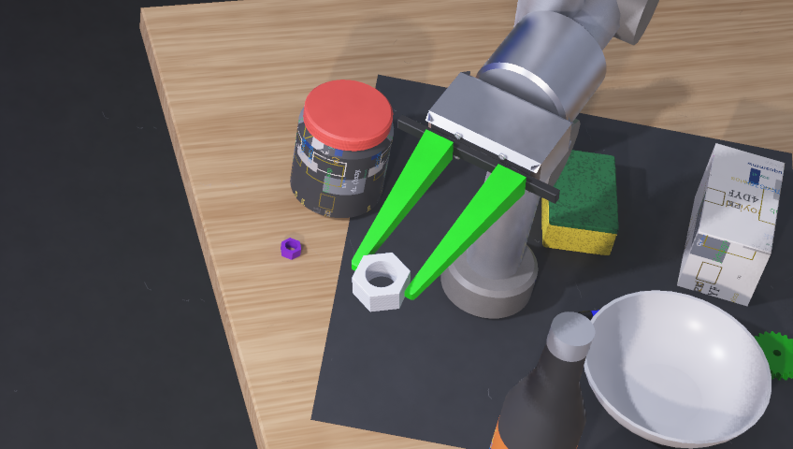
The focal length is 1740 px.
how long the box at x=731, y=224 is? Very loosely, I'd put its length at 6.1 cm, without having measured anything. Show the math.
Depth ~ 154.4 cm
Endpoints: (712, 296), (753, 155)
Span in pixels = sqrt((753 - 712)**2 + (296 - 155)**2) = 147 px
Actual span = depth * span in pixels / focal length = 154.4 * 147 / 1740 = 13.0 cm
